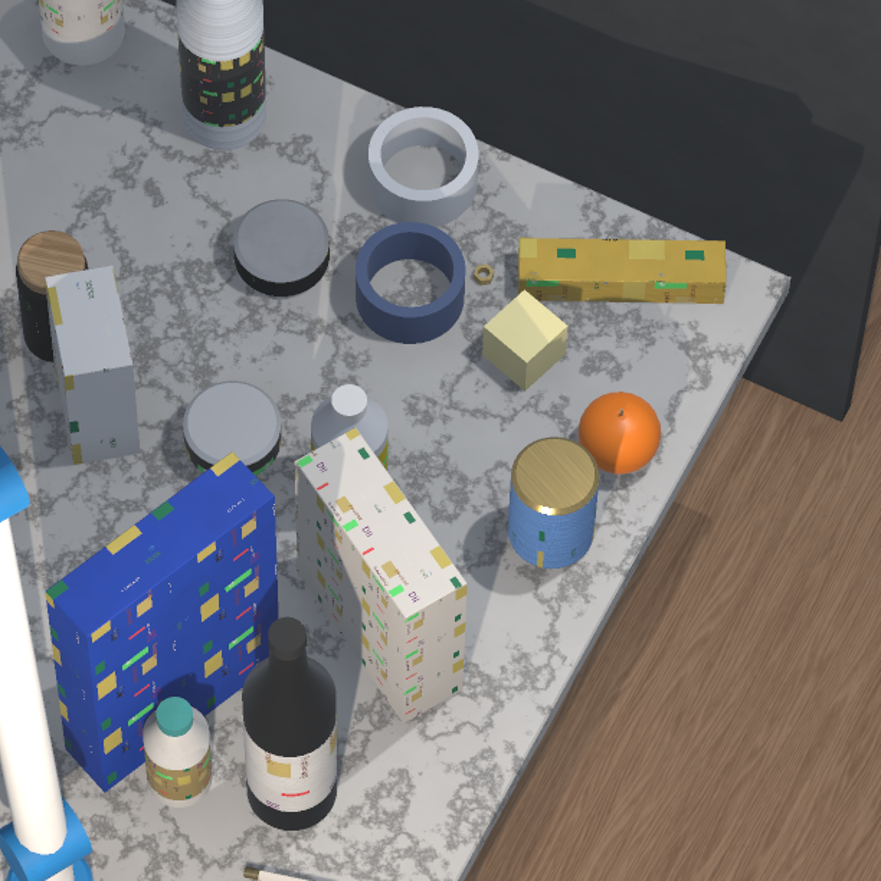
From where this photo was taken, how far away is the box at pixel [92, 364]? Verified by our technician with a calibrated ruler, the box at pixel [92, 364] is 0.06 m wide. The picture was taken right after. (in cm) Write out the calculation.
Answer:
True size ≈ 6.0 cm (your figure)
Edges: (57, 371), (130, 358)
Apparent size = √((130 - 57)² + (371 - 358)²) = 74 px
Focal length ≈ 4840 px
Distance from the camera = focal length · true size / apparent size = 4840 · 6.0 / 74 = 392.4 cm
